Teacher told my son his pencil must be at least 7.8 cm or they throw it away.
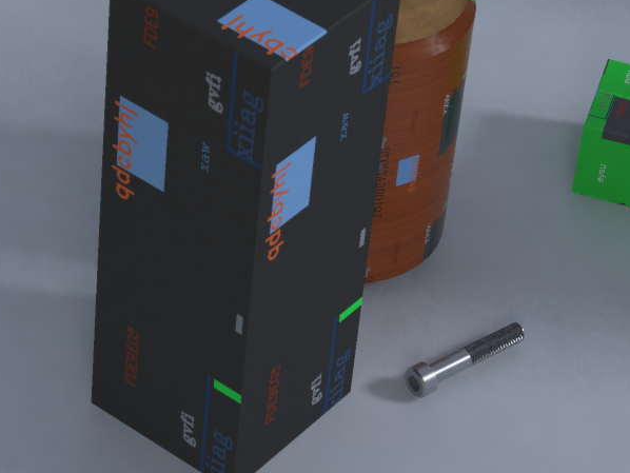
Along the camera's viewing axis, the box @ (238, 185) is 92.7 cm out.
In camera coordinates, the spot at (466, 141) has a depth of 117.6 cm.
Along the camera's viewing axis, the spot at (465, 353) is 106.4 cm out.
